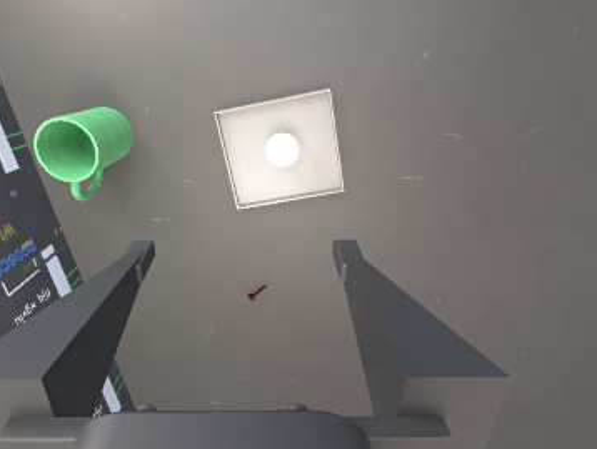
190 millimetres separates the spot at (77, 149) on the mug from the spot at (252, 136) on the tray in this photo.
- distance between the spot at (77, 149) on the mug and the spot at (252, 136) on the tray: 190 millimetres
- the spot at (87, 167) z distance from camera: 369 millimetres
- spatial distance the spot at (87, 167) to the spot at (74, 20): 150 millimetres
